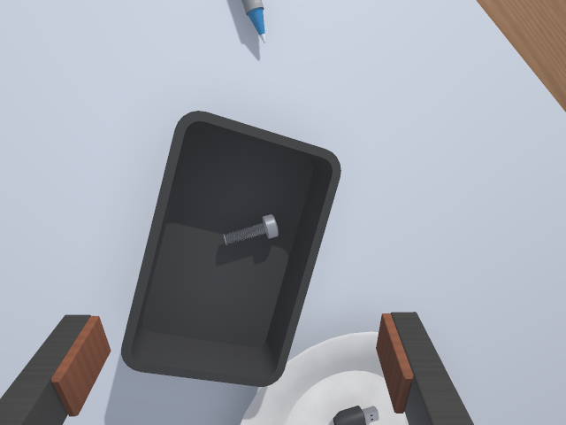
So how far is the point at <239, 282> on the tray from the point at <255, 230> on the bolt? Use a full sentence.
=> The point at <239, 282> on the tray and the point at <255, 230> on the bolt are 1.6 inches apart.
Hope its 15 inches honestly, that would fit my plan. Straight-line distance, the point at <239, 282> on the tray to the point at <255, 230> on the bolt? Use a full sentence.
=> Taking depth into account, the point at <239, 282> on the tray and the point at <255, 230> on the bolt are 1.6 inches apart.
